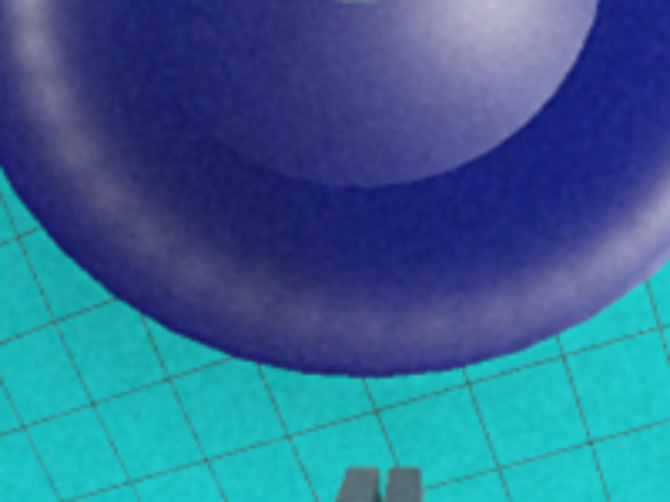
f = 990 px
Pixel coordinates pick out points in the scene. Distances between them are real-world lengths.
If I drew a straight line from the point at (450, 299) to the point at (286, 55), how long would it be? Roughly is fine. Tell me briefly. About 2 inches apart.
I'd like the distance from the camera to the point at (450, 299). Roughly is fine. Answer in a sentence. Its depth is about 7 inches.
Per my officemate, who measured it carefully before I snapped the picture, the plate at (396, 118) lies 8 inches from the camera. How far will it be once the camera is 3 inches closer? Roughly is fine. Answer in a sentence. That comes to 5 inches.
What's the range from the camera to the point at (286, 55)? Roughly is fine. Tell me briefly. 8 inches.
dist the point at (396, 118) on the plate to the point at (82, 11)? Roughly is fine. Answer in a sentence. I get 3 inches.
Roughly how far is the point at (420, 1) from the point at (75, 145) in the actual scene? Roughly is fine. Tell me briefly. Straight line: 3 inches.
